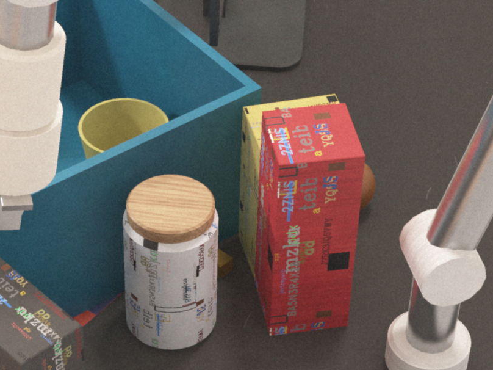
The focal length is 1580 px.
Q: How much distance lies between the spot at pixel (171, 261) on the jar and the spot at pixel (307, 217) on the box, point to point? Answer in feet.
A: 0.4
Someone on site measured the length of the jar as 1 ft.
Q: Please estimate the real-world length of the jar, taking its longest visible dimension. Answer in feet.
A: 1
